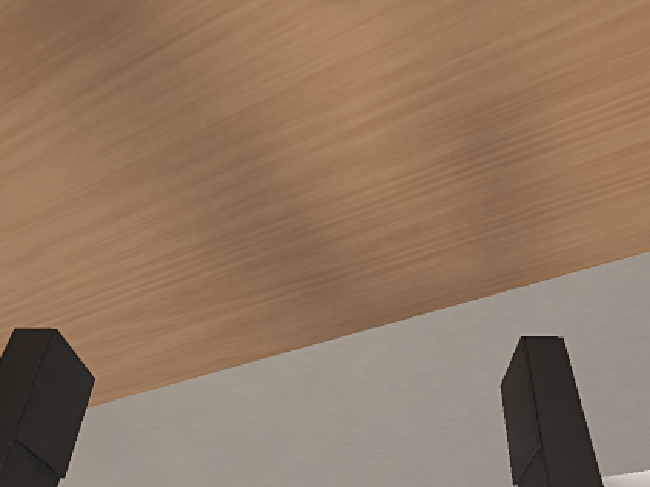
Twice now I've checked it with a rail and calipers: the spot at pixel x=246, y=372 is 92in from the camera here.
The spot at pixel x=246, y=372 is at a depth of 92in.
